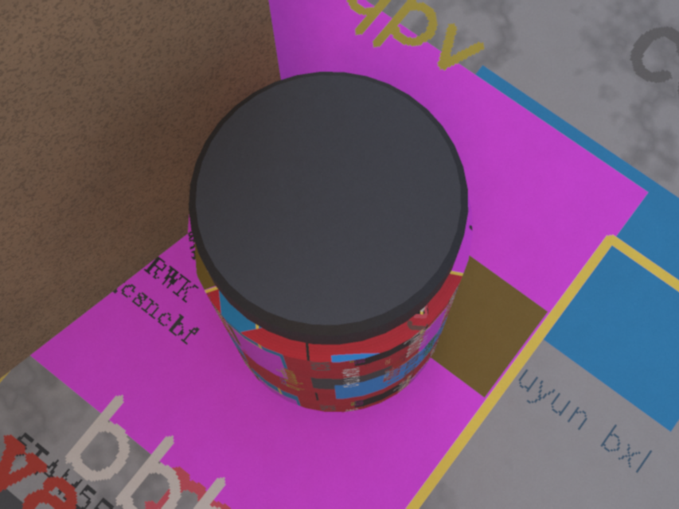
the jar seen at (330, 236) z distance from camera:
244 mm
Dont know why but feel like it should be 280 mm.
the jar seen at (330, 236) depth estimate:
244 mm
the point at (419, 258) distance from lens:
242 mm
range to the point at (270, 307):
239 mm
